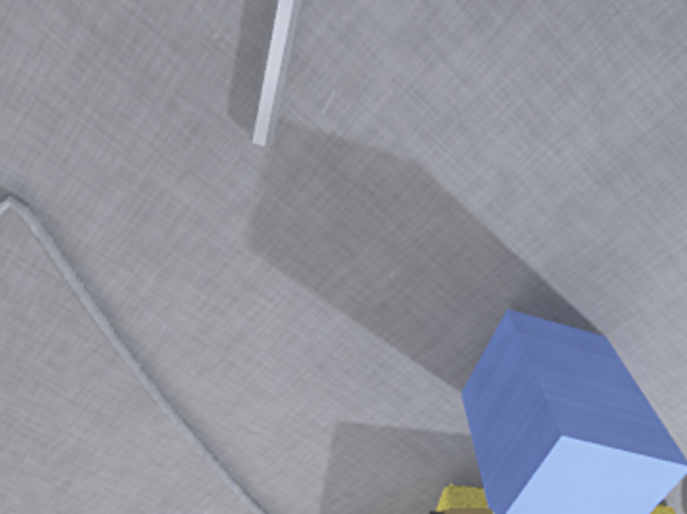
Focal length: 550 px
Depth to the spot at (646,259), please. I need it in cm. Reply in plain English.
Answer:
The depth is 16.6 cm.
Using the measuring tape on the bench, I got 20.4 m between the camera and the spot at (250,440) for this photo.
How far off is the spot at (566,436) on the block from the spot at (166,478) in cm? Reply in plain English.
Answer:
About 15.7 cm, straight-line.
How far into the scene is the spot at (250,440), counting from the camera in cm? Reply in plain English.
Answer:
Roughly 20.4 cm. The 20.4 m figure must have the wrong number or unit.
